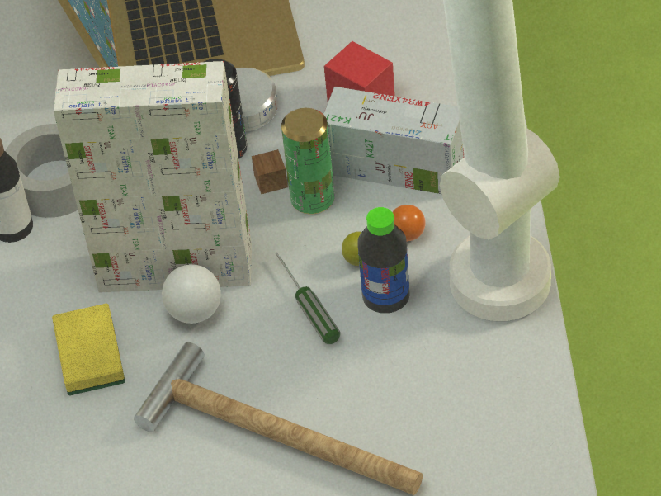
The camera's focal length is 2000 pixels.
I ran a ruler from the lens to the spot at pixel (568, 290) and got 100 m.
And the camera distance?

It looks closer to 3.1 m, so I'd double-check that 100 m.

